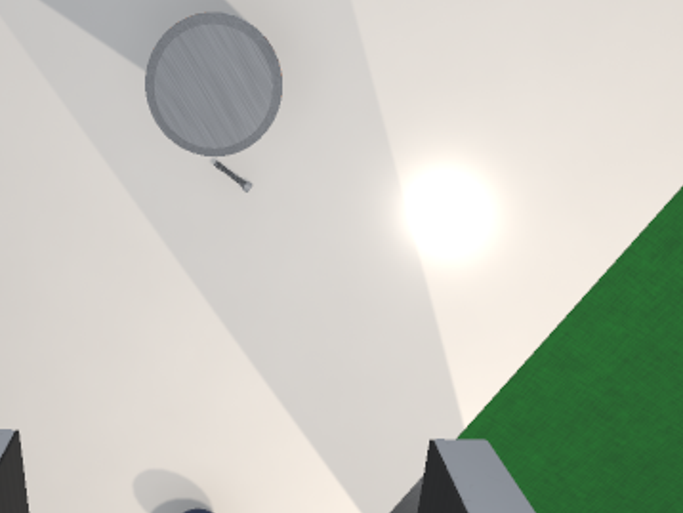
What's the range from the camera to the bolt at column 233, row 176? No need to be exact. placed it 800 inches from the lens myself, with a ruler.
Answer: Roughly 15 inches. The 800 inches figure must have the wrong number or unit.
